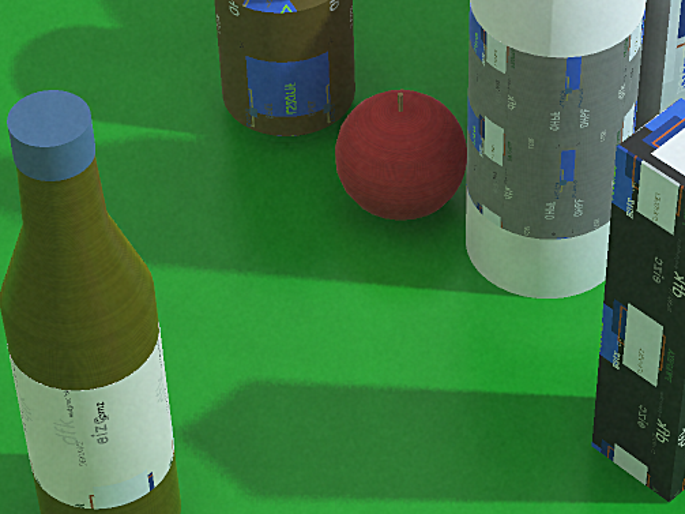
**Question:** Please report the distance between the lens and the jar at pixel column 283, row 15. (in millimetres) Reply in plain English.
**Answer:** About 1134 millimetres from the camera.

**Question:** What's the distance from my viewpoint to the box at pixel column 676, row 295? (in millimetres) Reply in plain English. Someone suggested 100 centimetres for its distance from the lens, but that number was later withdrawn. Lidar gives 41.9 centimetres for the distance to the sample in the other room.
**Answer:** The camera is 947 millimetres from the box at pixel column 676, row 295.

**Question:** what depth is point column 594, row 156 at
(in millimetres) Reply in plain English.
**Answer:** Depth: 1058 millimetres.

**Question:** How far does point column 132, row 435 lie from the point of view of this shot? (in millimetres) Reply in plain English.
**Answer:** Estimated at 966 millimetres.

